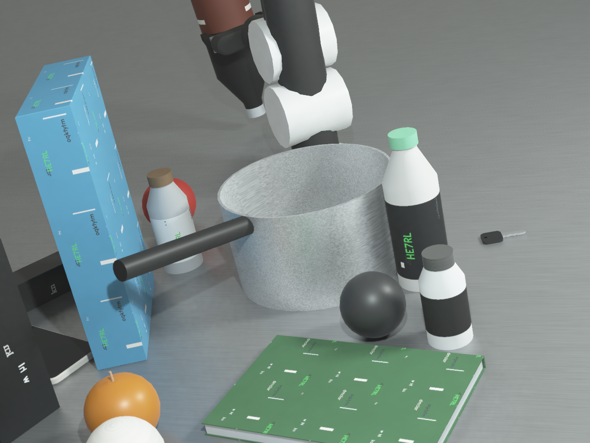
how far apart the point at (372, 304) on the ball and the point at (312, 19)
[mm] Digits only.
476

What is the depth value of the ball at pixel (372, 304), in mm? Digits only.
969

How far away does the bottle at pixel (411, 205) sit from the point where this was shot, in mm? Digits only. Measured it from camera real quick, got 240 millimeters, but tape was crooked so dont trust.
1030

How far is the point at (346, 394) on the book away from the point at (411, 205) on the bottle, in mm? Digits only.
226

